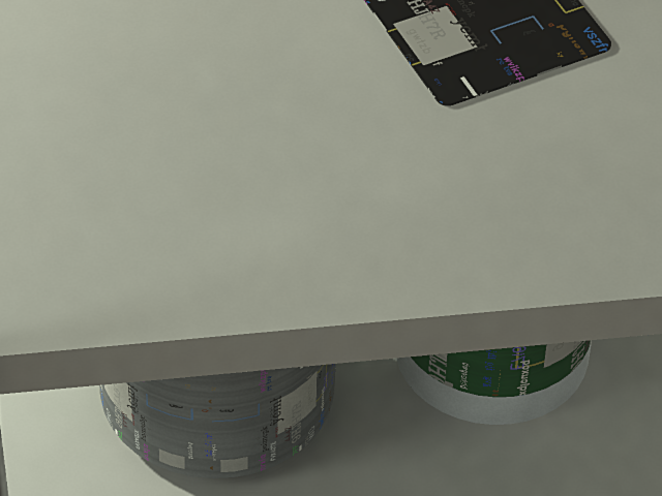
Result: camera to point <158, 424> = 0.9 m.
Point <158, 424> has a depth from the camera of 0.9 m.
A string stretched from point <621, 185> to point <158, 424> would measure 0.224 m.
